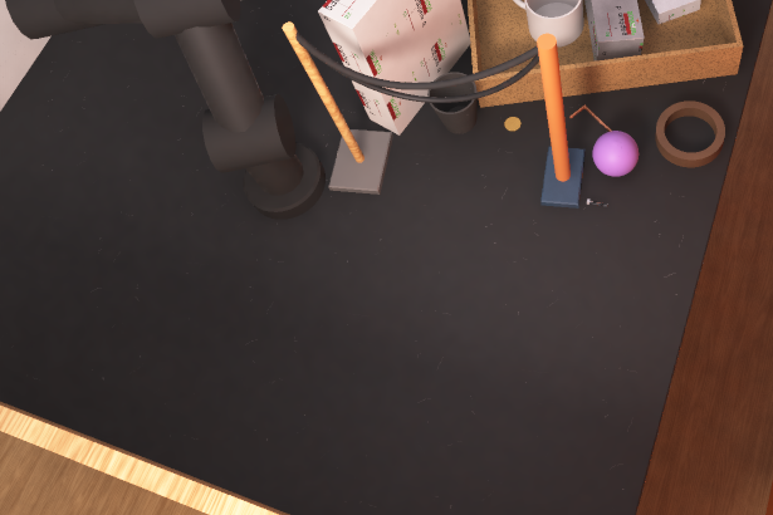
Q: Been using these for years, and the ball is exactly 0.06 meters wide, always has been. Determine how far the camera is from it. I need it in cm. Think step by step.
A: True span ≈ 6.0 cm (from the question)
Edges: (593, 153), (637, 153)
Span in the image = 637 - 593 = 44 px
Focal length ≈ 890 px
Distance = focal length × true span / span in the image = 890 × 6.0 / 44 = 121.4 cm
